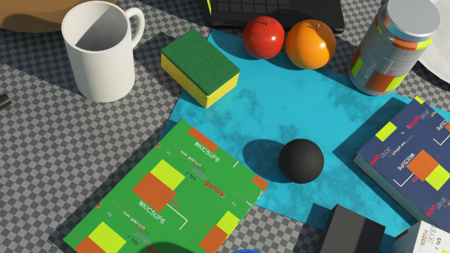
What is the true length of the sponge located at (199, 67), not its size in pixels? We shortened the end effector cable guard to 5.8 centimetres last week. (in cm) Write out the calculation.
Depth ≈ 66.8 cm
Edge pixels: (172, 41), (226, 92)
Size in the image = √((226 - 172)² + (92 - 41)²) = 74 px
Focal length ≈ 490 px
Actual size = depth × size in the image / focal length = 66.8 × 74 / 490 = 10.1 cm
